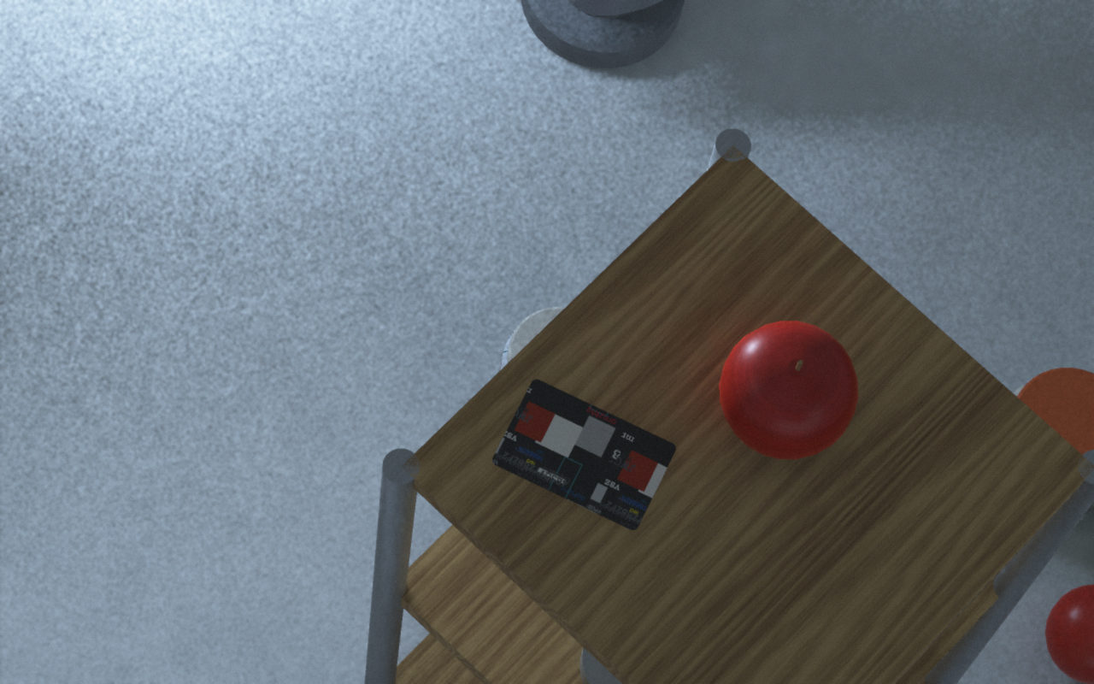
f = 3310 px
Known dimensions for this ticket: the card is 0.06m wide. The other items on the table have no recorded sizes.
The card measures 0.06m across.
